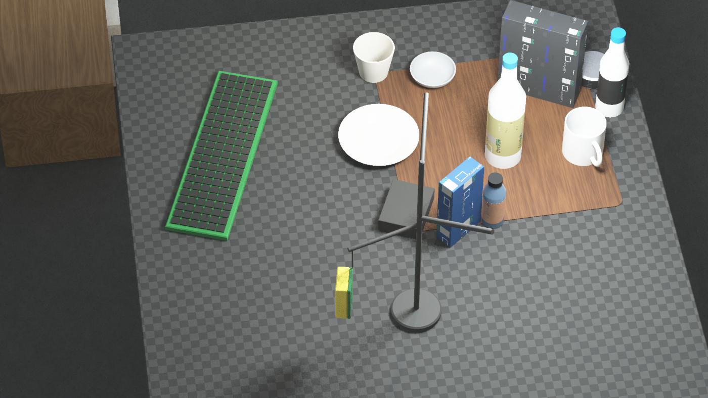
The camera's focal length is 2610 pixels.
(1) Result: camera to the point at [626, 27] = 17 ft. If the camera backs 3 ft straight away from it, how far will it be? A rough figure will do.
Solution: 20 ft
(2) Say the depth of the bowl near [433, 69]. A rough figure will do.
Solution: 14 ft
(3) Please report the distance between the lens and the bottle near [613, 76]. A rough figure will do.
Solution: 13 ft
